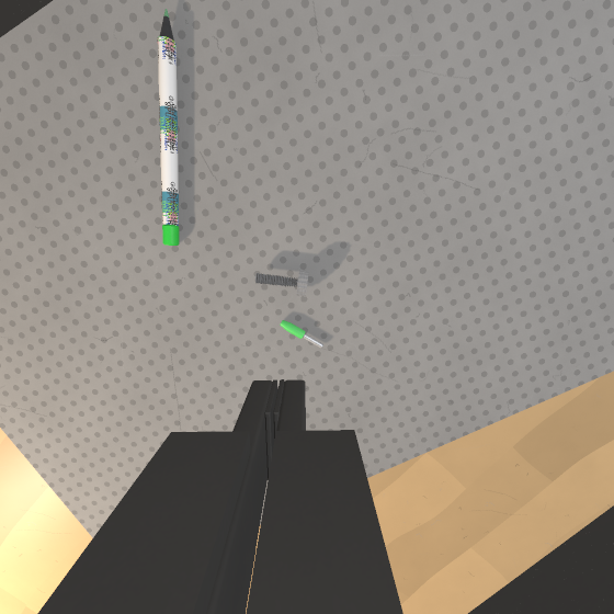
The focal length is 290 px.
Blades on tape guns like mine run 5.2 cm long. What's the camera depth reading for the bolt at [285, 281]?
That's 21.3 cm.
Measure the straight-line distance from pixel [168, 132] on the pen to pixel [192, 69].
approx 4.6 cm
